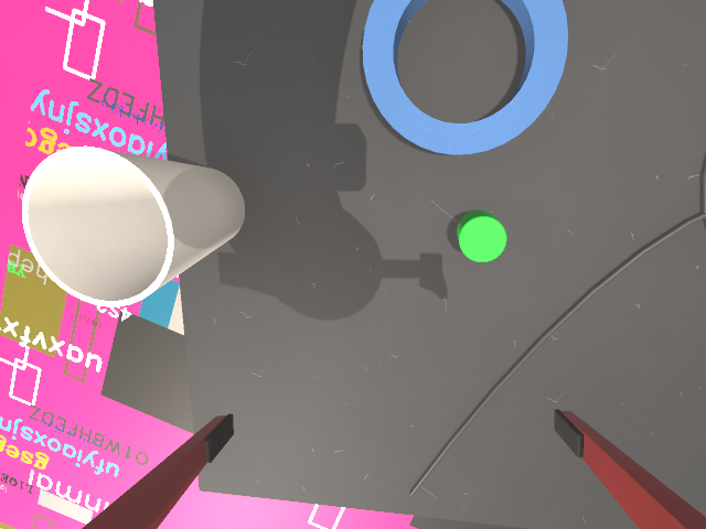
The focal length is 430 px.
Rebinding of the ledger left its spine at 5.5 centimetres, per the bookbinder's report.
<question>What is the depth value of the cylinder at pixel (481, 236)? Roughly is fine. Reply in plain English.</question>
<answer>The cylinder at pixel (481, 236) sits about 24 centimetres away.</answer>
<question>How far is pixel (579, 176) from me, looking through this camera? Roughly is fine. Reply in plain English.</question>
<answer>It's 25 centimetres away.</answer>
